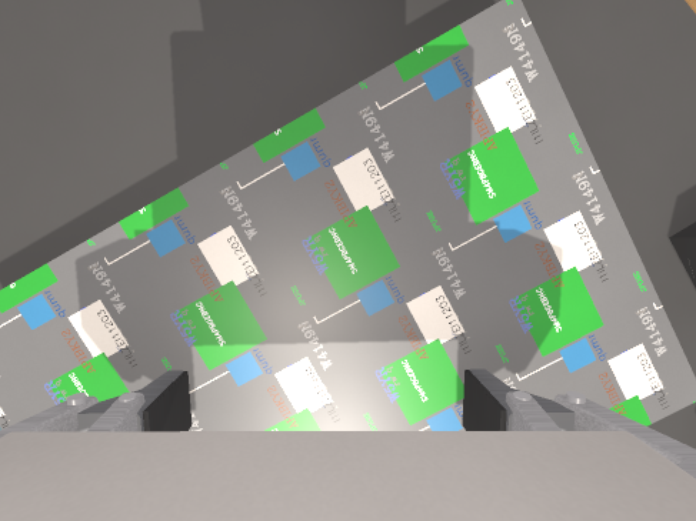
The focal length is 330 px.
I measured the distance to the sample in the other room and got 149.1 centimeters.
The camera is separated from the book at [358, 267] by 12.3 centimeters.
